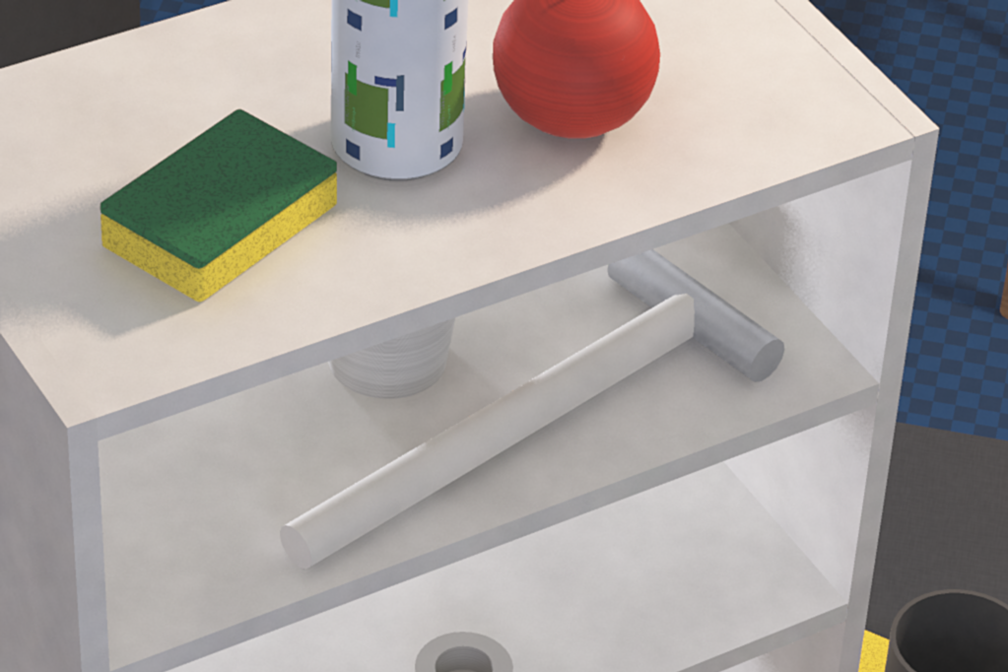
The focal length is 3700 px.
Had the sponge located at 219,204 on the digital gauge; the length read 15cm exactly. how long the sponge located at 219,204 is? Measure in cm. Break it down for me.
Physical size = 15.0 cm (from the question)
So the length is 15.0 cm.
